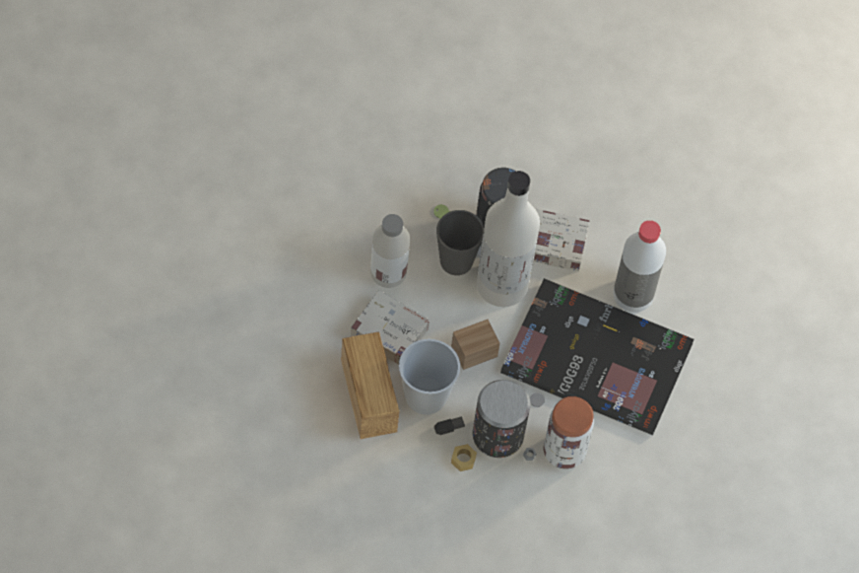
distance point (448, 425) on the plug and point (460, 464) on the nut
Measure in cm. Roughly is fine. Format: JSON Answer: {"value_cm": 6}
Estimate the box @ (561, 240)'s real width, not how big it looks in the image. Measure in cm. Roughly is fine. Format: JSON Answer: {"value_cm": 7}
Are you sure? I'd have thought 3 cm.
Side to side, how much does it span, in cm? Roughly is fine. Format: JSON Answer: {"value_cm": 7}
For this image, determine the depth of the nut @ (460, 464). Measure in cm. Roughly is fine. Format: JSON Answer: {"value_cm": 382}
